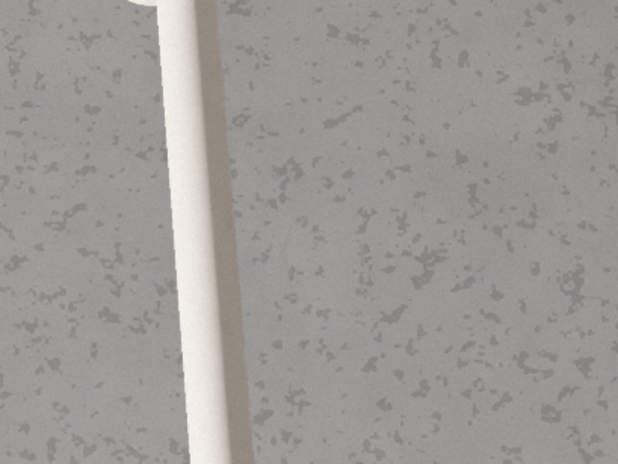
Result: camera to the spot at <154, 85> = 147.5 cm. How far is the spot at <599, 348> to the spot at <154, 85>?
17.1 cm
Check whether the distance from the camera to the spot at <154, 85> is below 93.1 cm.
No
